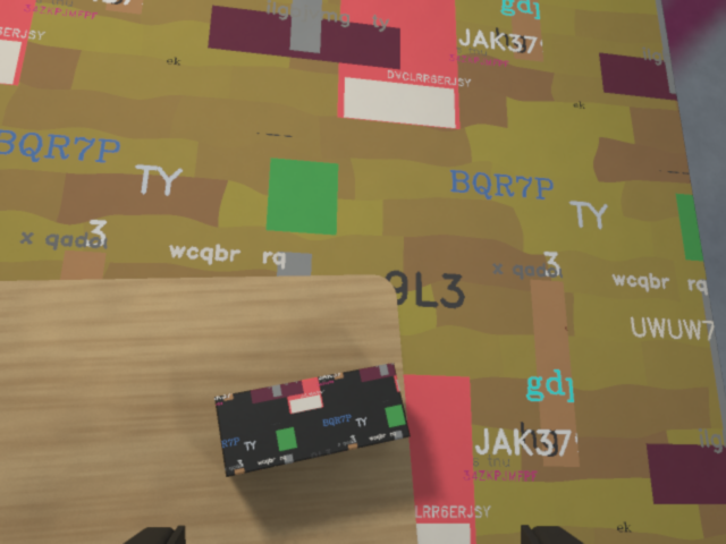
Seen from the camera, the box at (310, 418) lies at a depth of 28.5 cm.
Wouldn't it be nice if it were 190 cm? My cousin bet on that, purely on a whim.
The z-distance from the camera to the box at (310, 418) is 28.5 cm.
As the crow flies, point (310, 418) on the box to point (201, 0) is 26.8 cm.
